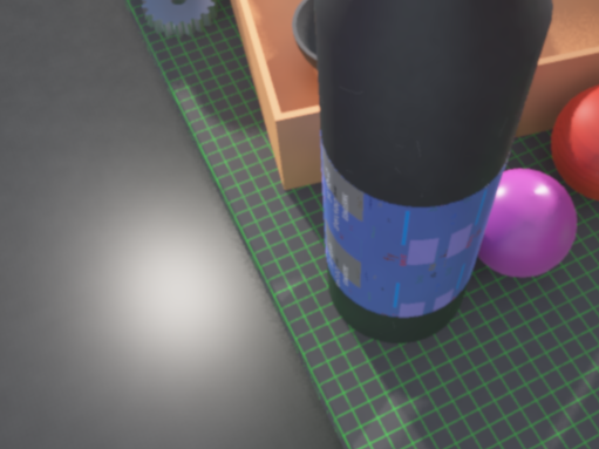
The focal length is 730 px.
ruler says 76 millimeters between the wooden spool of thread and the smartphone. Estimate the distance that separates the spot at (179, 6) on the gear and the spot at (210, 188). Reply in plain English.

Close to 926 millimeters.

